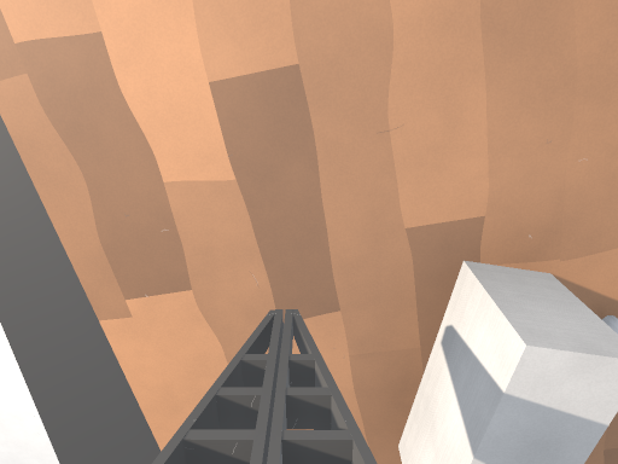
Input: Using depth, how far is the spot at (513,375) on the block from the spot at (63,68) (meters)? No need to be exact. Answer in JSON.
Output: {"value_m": 0.19}
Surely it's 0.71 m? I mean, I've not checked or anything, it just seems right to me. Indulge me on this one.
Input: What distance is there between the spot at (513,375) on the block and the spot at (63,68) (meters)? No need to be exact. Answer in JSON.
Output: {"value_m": 0.19}
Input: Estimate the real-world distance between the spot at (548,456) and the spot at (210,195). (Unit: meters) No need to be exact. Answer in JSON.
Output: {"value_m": 0.16}
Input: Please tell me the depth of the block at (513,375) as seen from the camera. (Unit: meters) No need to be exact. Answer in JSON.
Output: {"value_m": 0.13}
